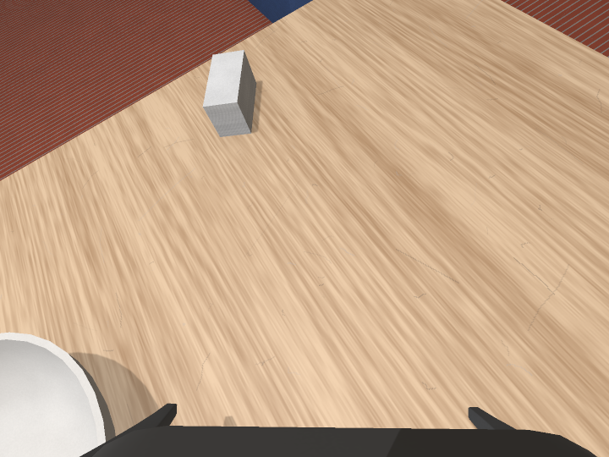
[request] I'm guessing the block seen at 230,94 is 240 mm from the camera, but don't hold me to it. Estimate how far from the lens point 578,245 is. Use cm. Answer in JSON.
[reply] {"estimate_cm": 16.8}
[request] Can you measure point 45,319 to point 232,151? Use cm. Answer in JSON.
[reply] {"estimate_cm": 14.2}
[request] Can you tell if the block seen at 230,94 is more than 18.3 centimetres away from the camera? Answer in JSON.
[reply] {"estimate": true}
